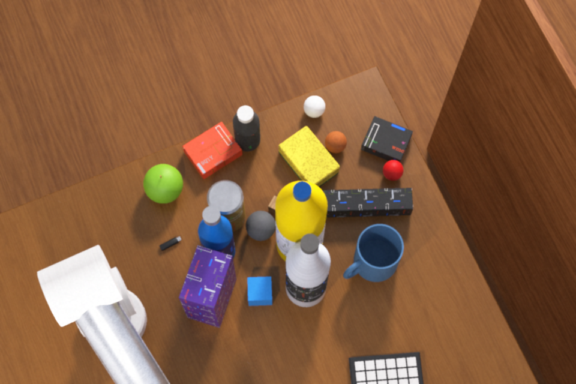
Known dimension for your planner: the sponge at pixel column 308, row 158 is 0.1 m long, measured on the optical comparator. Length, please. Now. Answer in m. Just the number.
0.1

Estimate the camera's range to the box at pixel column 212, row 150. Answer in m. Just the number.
1.7

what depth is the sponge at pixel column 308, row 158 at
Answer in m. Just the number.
1.7

